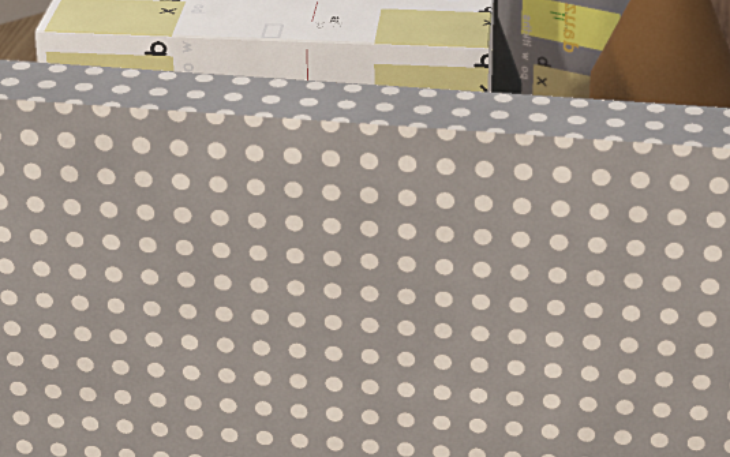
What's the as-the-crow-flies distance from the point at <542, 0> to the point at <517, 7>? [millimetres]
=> 17 millimeters
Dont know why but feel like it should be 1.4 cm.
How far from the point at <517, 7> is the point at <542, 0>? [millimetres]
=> 17 millimeters
